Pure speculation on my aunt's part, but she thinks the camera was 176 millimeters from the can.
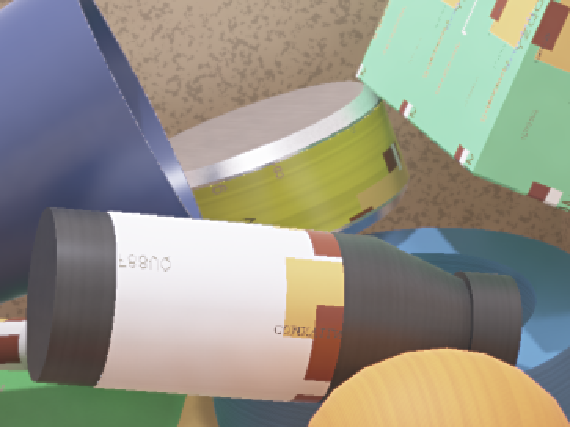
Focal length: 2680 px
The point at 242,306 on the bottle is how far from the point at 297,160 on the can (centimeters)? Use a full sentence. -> The Euclidean distance from the point at 297,160 on the can to the point at 242,306 on the bottle measures 12.1 centimetres.
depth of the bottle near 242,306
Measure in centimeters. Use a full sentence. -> The distance from the camera to the bottle near 242,306 is 65.9 centimetres.
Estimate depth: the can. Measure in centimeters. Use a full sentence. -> The camera sees the can at a depth of 77 centimetres.
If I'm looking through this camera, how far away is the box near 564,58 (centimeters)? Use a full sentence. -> The camera is separated from the box near 564,58 by 70.1 centimetres.
